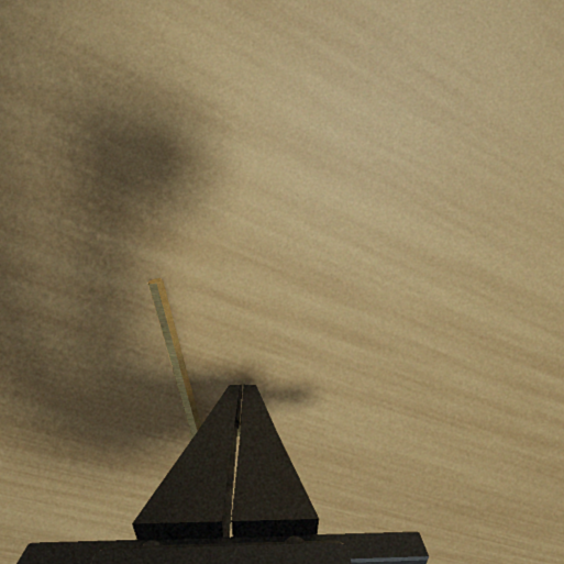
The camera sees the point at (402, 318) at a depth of 13 cm.
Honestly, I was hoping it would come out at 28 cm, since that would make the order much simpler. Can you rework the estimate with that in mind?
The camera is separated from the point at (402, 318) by 13 cm.
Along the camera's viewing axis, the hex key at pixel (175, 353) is 12 cm out.
